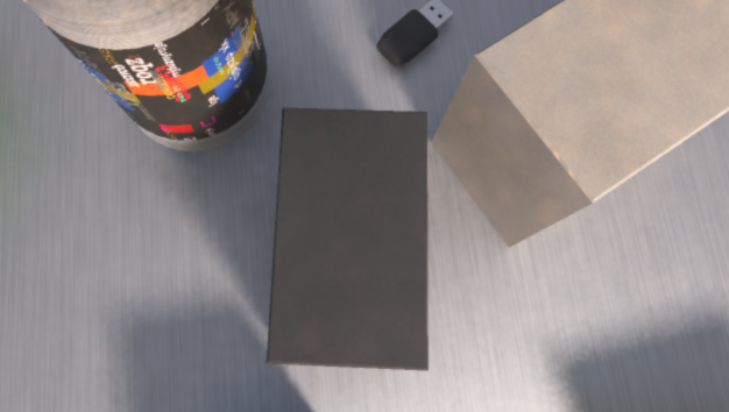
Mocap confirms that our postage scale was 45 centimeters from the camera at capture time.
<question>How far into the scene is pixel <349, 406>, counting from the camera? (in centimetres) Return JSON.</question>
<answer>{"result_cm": 22.8}</answer>
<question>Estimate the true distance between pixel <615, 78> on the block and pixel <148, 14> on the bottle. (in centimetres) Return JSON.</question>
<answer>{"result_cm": 13.5}</answer>
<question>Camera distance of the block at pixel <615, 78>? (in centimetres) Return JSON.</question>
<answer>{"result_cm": 17.6}</answer>
